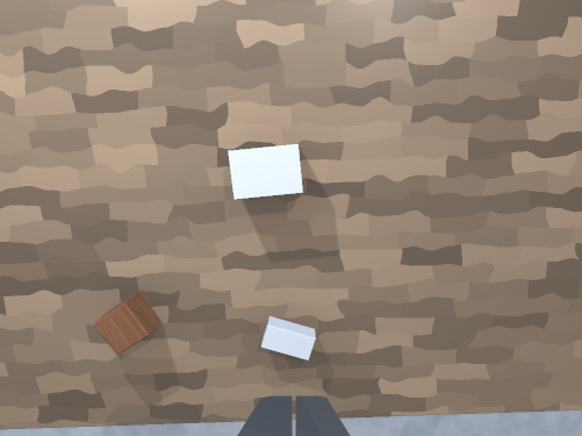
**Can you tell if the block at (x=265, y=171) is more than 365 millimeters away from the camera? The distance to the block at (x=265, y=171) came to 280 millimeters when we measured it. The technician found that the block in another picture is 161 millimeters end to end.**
no

